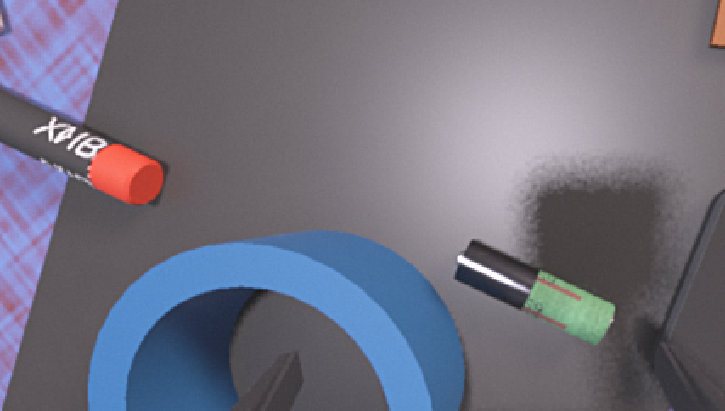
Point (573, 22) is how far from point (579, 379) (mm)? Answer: 113 millimeters
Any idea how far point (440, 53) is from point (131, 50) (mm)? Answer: 106 millimeters
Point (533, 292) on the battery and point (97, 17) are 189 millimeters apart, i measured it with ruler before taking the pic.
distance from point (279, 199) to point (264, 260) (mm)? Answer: 58 millimeters
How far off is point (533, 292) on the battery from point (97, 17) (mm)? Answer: 189 millimeters
